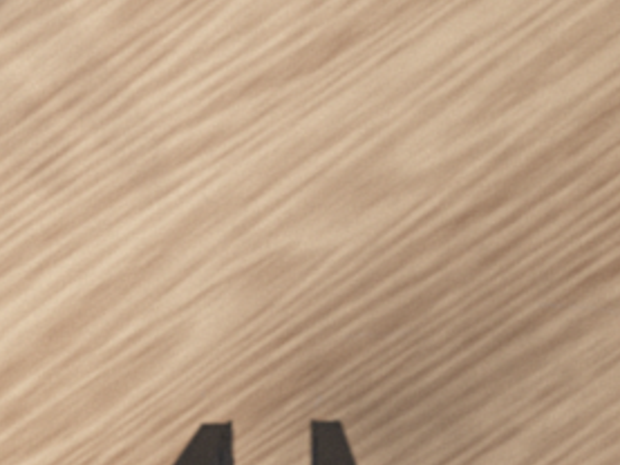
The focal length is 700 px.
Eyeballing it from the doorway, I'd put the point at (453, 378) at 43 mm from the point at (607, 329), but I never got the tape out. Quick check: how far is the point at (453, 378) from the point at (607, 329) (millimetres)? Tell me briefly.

Straight line: 49 mm.

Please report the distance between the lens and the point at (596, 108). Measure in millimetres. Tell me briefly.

I'd estimate 203 mm.

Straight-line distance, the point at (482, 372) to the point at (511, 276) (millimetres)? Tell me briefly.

That's roughly 31 mm.

